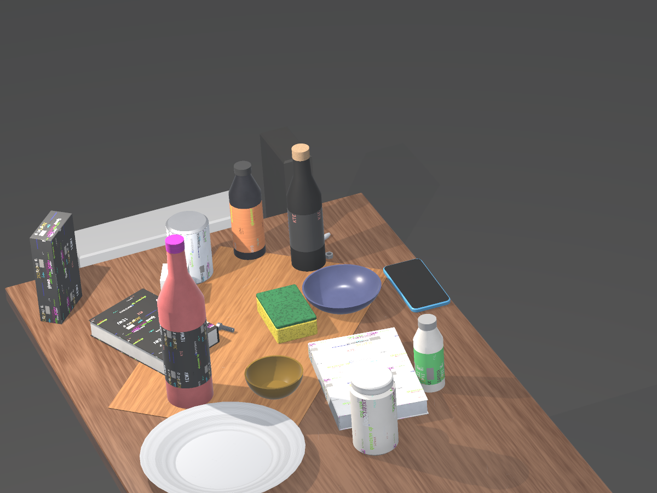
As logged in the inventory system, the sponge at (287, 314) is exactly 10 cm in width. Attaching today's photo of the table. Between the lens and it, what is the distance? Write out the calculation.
Physical size ≈ 10.0 cm (from the question)
Opposite edges: (263, 319), (310, 307)
Apparent size = √((310 − 263)² + (319 − 307)²) = 49 px
Focal length ≈ 2930 px
Depth = focal length × physical size / apparent size = 2930 × 10.0 / 49 = 598.0 cm
